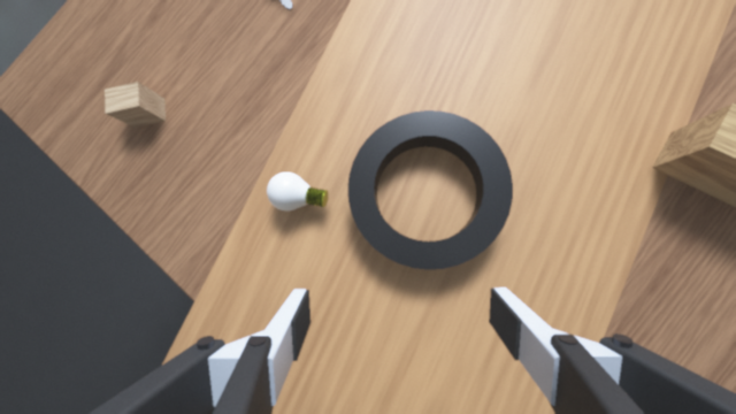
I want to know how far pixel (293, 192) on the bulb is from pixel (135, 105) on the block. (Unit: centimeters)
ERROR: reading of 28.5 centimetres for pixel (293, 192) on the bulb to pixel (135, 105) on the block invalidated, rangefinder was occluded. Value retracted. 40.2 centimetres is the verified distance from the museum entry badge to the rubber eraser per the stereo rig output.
~15.6 centimetres

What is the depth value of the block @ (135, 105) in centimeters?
~25.7 centimetres

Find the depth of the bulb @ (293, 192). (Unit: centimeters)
~23.1 centimetres

